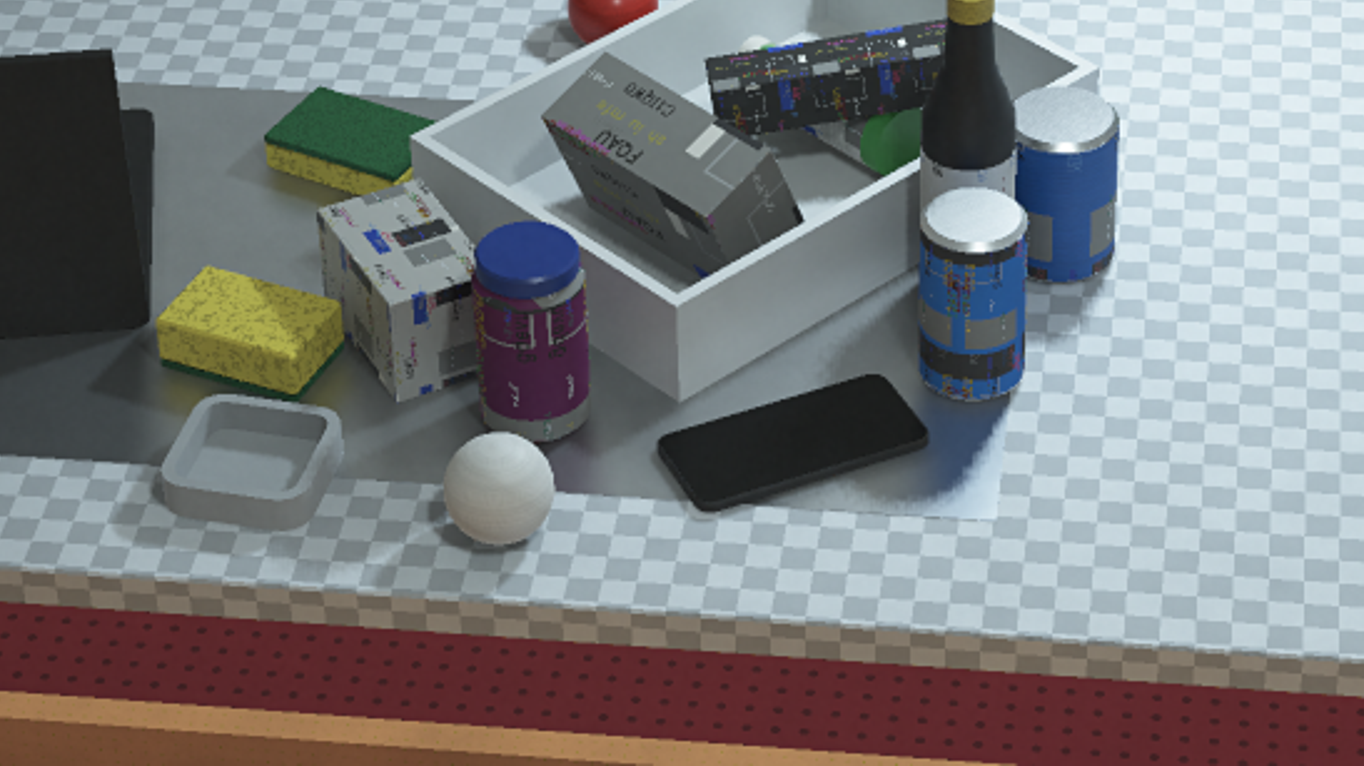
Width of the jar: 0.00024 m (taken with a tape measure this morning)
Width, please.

It looks closer to 0.07 m, so I'd double-check that 0.00024 m.

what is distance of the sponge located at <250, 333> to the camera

~2.57 m

